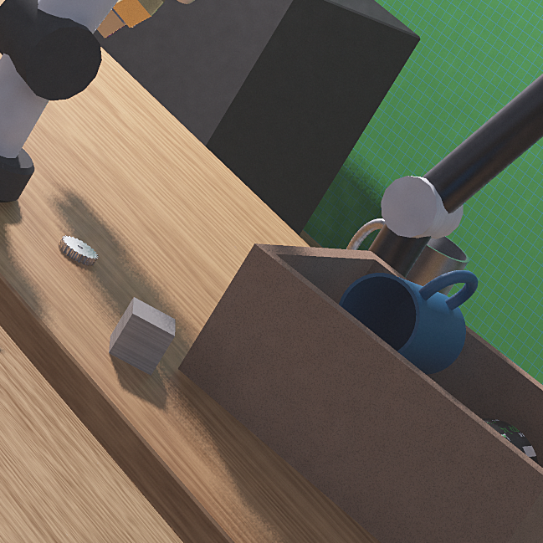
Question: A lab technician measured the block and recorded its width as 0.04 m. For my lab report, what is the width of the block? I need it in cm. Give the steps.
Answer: Real size ≈ 4.0 cm (as stated)
There's nothing to calculate: the width is 4.0 cm.
